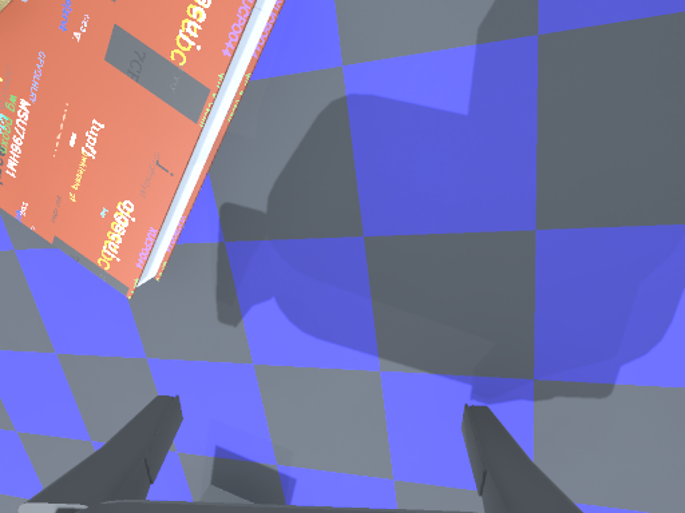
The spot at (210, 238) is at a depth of 16.8 cm.
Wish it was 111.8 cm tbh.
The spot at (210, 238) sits 16.8 cm from the camera.
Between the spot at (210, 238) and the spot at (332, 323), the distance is 5.5 cm.
